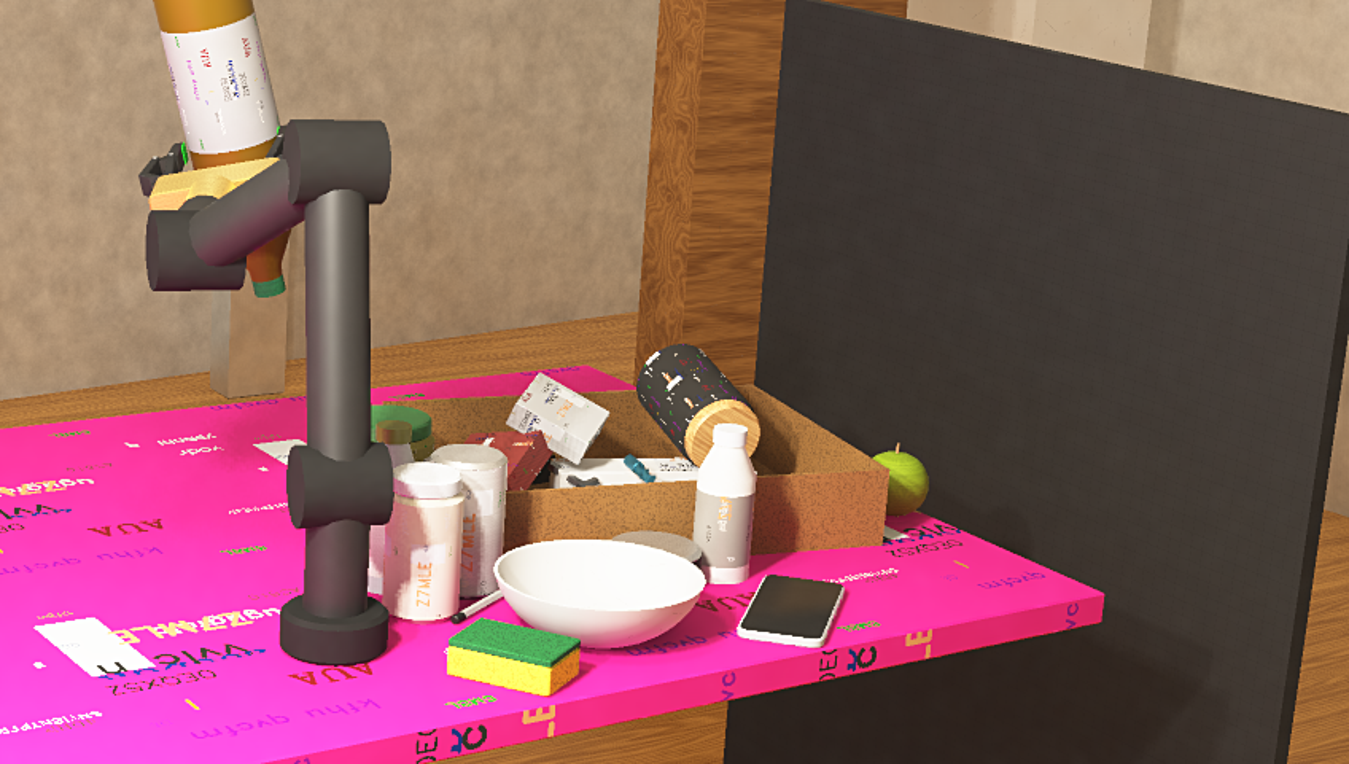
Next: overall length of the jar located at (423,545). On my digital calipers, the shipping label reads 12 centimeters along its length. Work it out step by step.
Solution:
Distance ≈ 210.8 cm
Endpoints: (419, 623), (427, 464)
Apparent size = √((427 − 419)² + (623 − 464)²) = 159 px
Focal length ≈ 2550 px
Real size = distance × apparent size ÷ focal length = 210.8 × 159 ÷ 2550 = 13.1 cm
